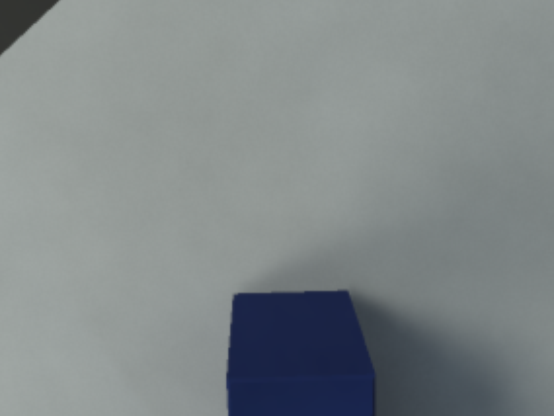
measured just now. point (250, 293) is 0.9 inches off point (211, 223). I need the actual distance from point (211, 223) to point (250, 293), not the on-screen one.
0.9 inches
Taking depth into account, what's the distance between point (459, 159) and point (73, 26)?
4.2 inches
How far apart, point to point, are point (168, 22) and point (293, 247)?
2.7 inches
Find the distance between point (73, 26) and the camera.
7.2 inches
